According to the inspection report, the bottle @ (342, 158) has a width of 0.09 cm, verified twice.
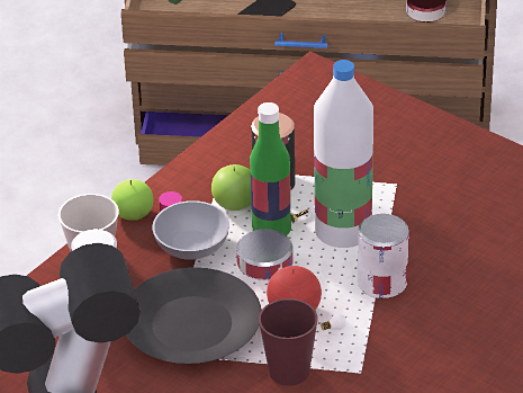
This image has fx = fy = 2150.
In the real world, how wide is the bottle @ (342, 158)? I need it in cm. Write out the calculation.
0.09 cm can't be right, so I'll go by the picture.
Distance ~ 318.5 cm
Edge pixels: (314, 153), (372, 153)
Apparent size = 372 - 314 = 58 px
Real size = distance * apparent size / focal length = 318.5 * 58 / 2150 = 8.6 cm
